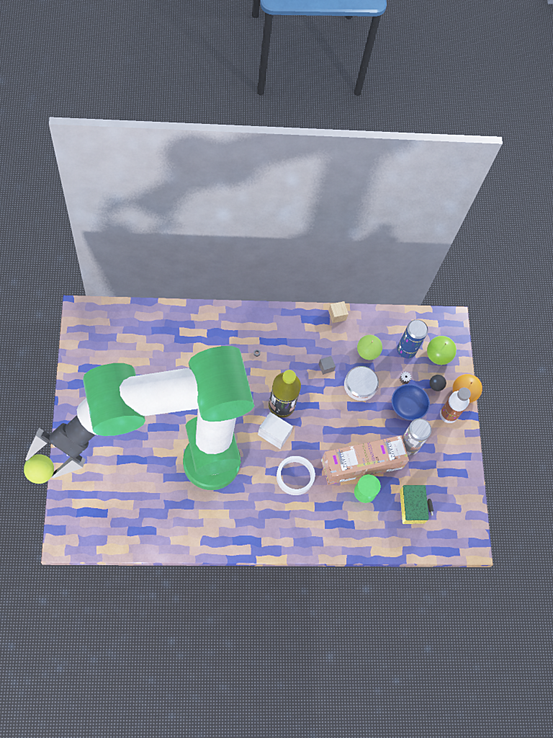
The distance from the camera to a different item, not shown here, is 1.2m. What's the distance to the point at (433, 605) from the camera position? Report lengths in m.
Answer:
2.99m
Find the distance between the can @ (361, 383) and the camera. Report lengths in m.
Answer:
2.41m
